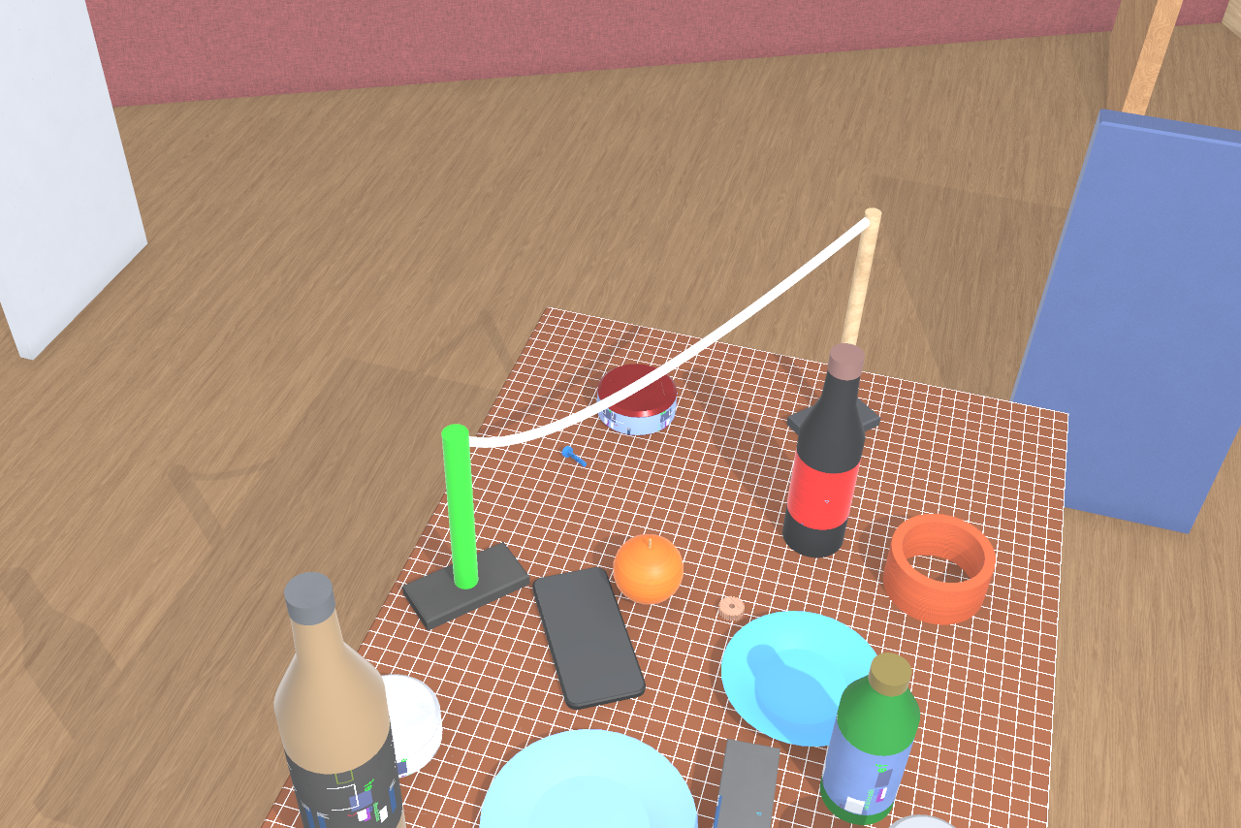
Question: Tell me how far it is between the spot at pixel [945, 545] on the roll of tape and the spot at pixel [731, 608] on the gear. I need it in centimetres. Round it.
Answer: 22 cm

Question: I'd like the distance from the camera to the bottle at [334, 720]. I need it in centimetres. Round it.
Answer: 87 cm

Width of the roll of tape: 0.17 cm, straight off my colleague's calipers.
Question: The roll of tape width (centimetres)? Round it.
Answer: Roughly 9 cm. The 0.17 cm figure must have the wrong number or unit.

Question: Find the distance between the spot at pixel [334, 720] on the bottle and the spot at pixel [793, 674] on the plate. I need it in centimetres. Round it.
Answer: 45 cm

